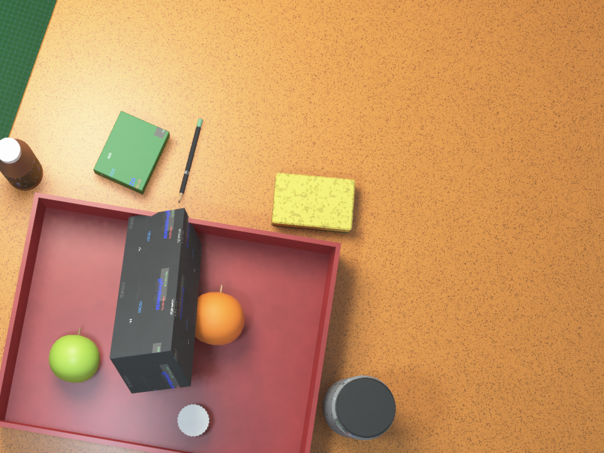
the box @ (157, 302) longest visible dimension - 0.24 m
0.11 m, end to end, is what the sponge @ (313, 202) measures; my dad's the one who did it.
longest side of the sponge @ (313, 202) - 0.11 m
